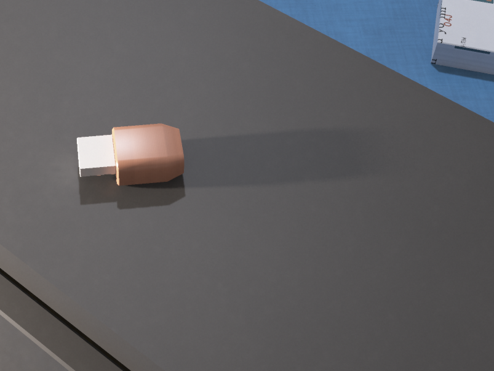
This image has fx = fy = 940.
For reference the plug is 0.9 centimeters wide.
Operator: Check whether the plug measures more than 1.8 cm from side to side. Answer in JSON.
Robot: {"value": false}
